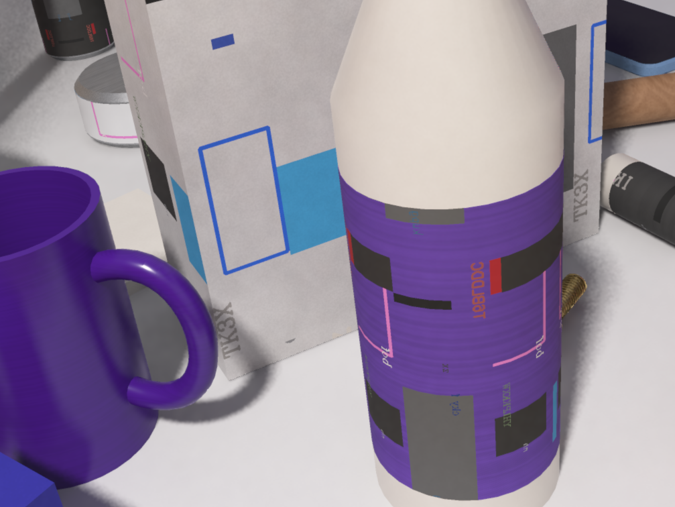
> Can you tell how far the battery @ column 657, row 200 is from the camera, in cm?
41.3 centimetres.
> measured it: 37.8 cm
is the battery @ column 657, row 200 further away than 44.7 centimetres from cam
Nope.
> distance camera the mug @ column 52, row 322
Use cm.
27.8 centimetres.
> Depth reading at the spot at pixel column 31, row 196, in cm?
31.6 centimetres.
